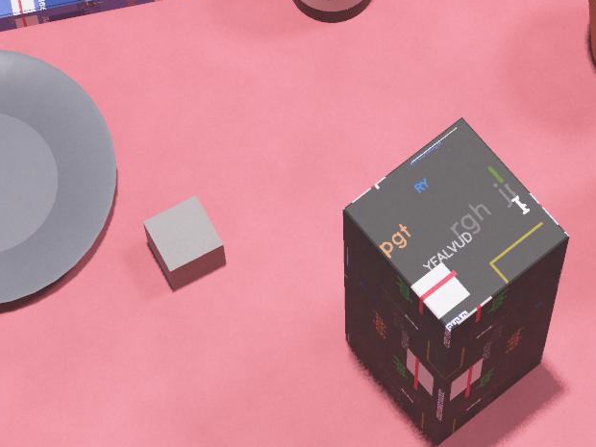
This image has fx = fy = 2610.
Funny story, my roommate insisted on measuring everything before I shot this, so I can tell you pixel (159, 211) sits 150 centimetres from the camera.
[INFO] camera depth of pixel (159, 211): 150 centimetres
